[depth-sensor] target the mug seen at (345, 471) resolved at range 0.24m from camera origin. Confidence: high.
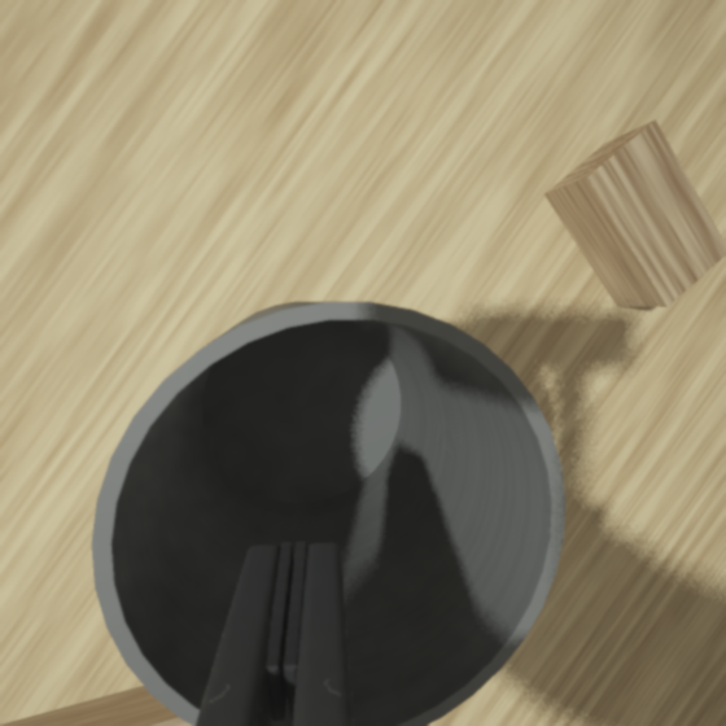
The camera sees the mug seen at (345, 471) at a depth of 0.24m.
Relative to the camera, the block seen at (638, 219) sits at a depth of 0.22m.
